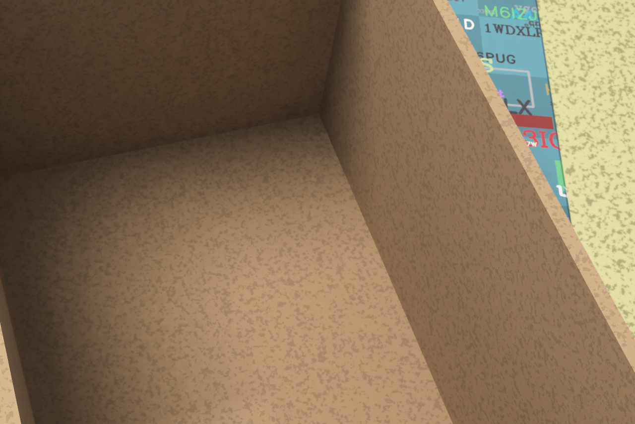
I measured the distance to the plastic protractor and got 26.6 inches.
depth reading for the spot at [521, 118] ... 23.9 inches
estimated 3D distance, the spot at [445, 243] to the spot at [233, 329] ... 4.7 inches
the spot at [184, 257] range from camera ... 20.6 inches
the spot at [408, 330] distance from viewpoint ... 20.4 inches
